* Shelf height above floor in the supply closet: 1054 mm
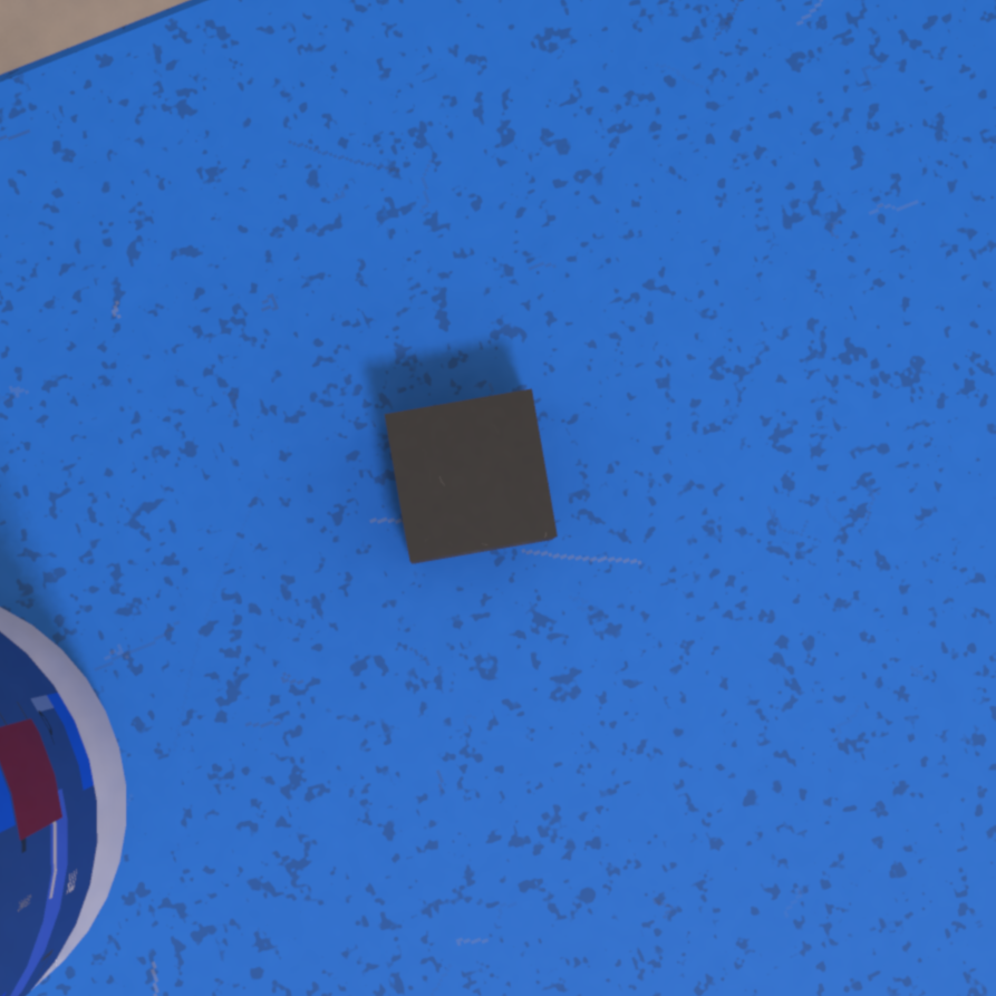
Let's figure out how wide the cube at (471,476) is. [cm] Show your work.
Distance from the camera ≈ 45.8 cm
Endpoints: (397, 489), (544, 463)
Size in pixels = √((544 - 397)² + (489 - 463)²) = 149 px
Focal length ≈ 2420 px
True size = distance from the camera × size in pixels / focal length = 45.8 × 149 / 2420 = 2.8 cm
